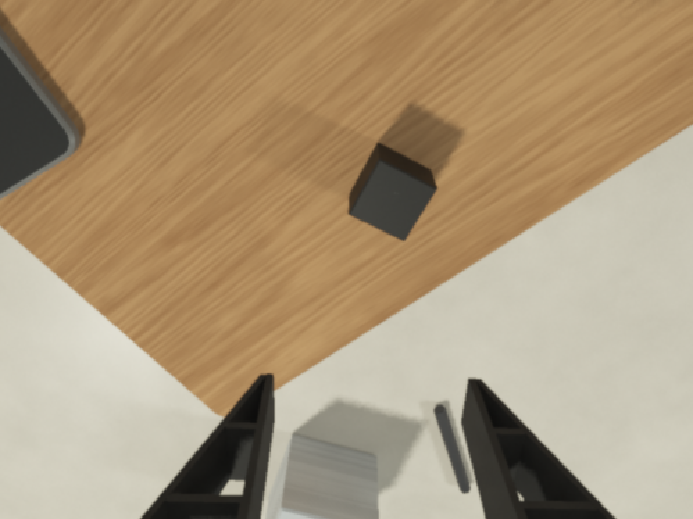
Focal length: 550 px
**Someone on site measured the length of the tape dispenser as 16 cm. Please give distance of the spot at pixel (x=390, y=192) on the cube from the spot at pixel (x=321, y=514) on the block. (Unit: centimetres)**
approx. 18 cm

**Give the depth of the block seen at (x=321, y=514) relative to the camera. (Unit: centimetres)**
approx. 29 cm

